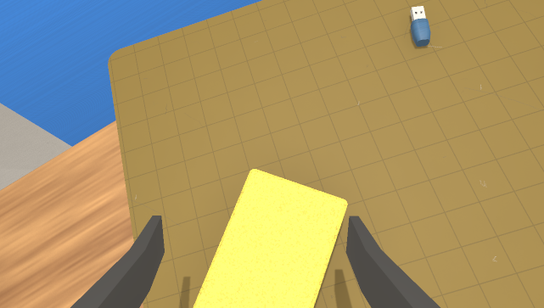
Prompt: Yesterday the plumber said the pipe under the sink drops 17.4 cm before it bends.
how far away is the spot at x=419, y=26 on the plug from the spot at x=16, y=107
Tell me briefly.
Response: Somewhere around 65.6 cm.

